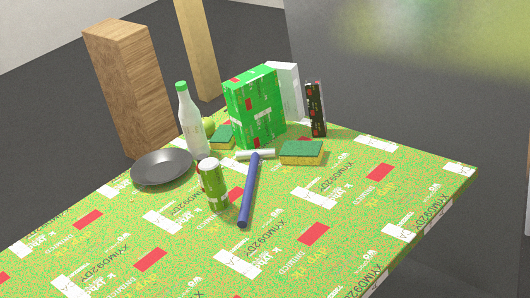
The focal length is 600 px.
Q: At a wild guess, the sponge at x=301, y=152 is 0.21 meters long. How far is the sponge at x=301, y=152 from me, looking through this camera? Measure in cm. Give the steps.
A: True size: about 11.6 cm
Opposite edges: (279, 152), (323, 153)
Size in the image = sqrt((323 - 279)^2 + (153 - 152)^2) = 44 px
Distance = focal length * true size / size in the image = 600 * 11.6 / 44 = 158.2 cm
